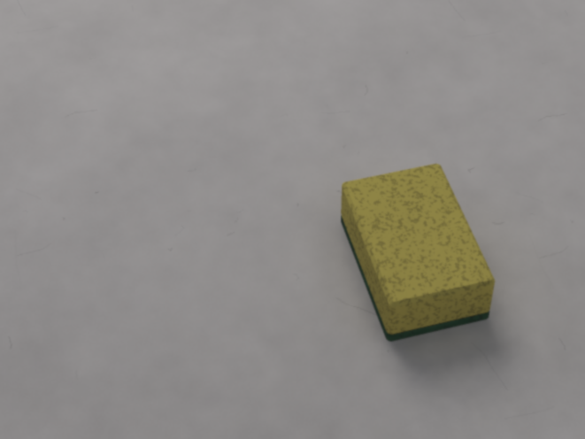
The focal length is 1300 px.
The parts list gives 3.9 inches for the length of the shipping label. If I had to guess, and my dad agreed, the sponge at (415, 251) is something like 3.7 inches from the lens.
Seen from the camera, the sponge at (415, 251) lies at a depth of 28.1 inches.
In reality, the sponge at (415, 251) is 2.6 inches wide.
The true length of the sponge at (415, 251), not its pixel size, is 3.8 inches.
